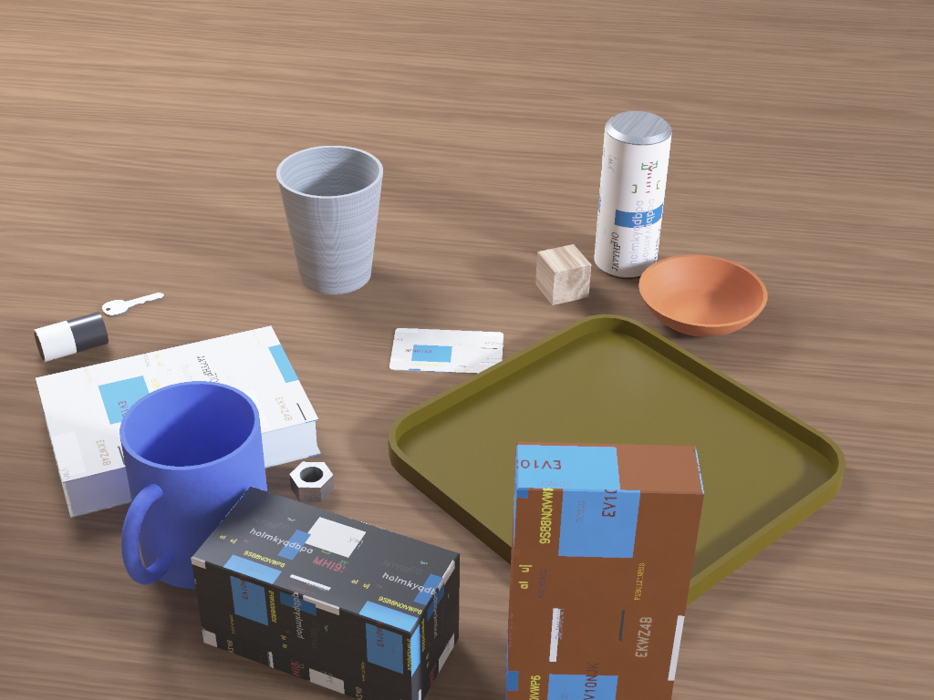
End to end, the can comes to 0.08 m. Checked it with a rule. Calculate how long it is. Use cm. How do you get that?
Actual size = 8.0 cm (your figure)
So the length is 8.0 cm.
